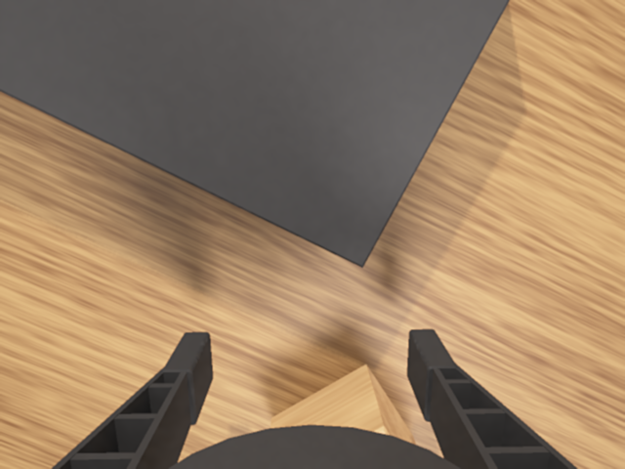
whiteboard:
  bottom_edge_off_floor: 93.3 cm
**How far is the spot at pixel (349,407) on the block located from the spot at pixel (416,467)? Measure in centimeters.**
10.2

